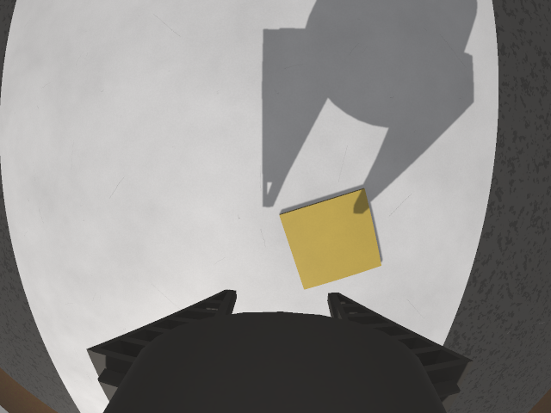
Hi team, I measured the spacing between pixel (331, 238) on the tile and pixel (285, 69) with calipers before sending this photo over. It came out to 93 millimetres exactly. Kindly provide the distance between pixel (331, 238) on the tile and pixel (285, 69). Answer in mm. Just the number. 93
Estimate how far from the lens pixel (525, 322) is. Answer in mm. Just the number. 170
